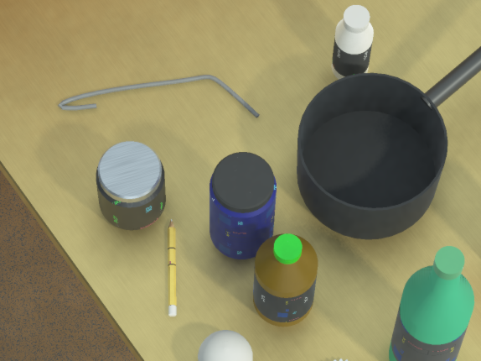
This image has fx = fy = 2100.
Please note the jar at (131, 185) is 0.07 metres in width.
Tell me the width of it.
0.07 metres
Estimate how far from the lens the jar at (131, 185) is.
2.2 metres
